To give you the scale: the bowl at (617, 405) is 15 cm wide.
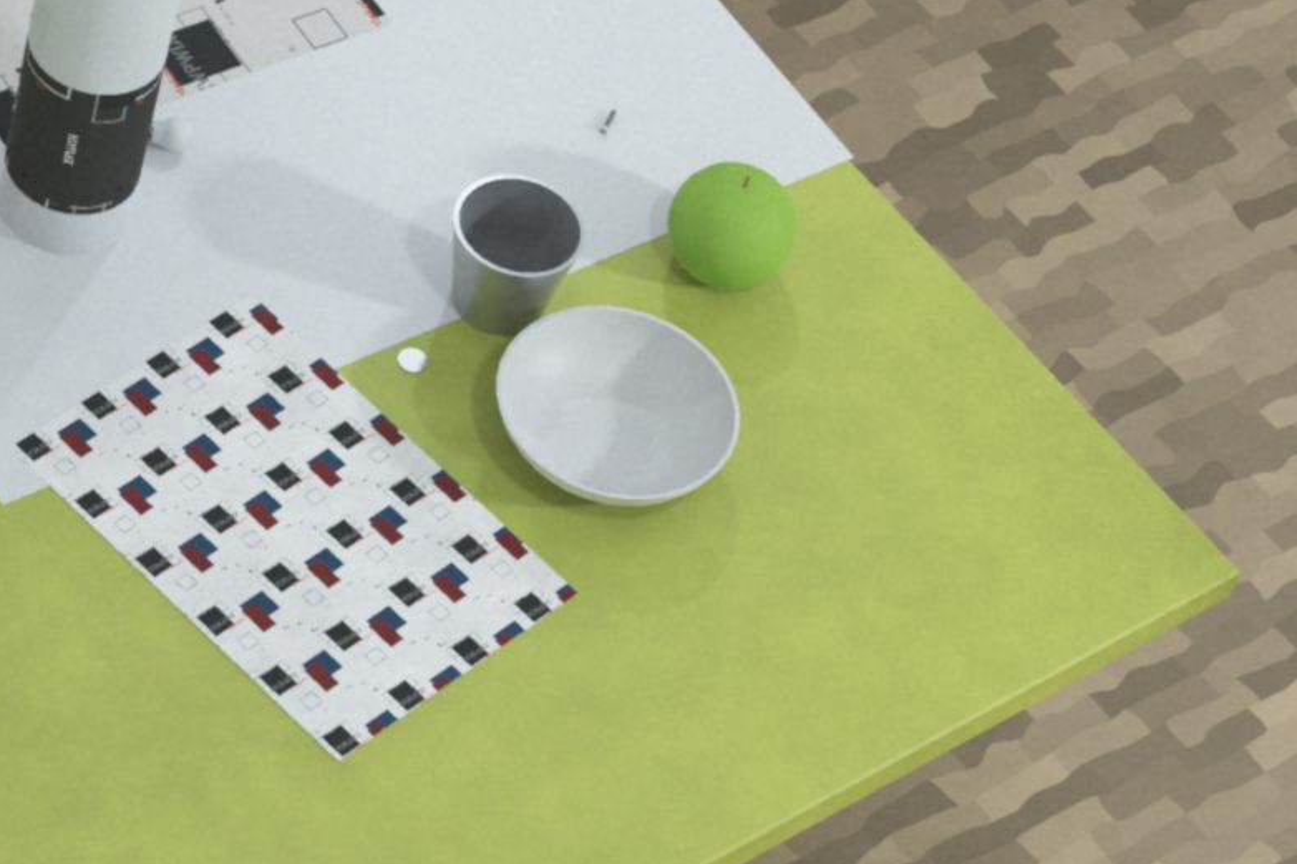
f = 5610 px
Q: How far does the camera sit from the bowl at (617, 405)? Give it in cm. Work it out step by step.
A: True size ~ 15.0 cm (your figure)
Edge pixels: (500, 367), (733, 445)
Size in the image = sqrt((733 - 500)**2 + (445 - 367)**2) = 246 px
Distance = focal length * true size / size in the image = 5610 * 15.0 / 246 = 342.1 cm
